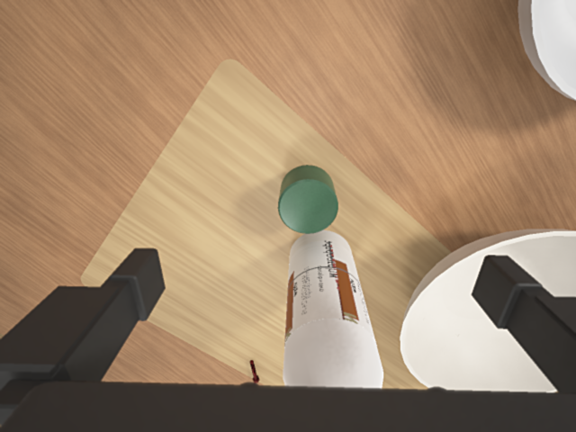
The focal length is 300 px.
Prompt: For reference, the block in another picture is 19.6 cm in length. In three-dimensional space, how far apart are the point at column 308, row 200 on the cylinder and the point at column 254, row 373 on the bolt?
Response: 20.5 cm.

